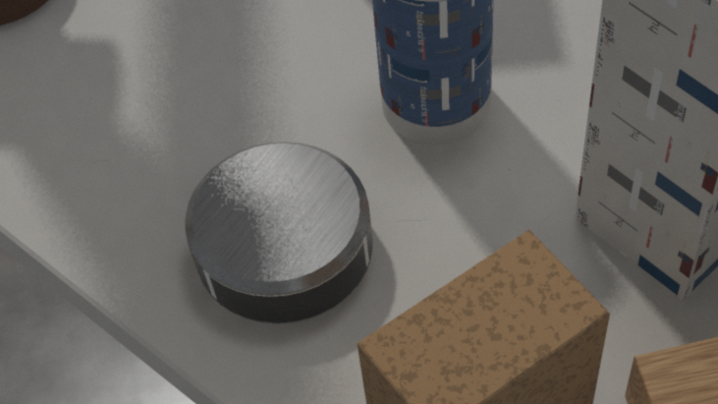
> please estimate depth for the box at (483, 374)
Somewhere near 474 mm.
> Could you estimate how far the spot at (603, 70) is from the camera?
It's roughly 523 mm from the lens.
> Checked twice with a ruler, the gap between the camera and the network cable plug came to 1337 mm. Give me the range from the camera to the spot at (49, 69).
The camera is 697 mm from the spot at (49, 69).
